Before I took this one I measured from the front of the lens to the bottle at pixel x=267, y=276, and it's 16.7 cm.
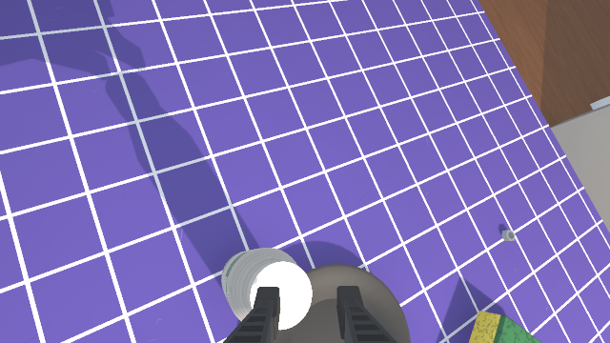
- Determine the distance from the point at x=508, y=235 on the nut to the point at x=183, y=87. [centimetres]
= 49.6
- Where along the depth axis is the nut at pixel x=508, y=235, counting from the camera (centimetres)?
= 43.8
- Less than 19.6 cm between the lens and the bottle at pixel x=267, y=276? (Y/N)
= Y
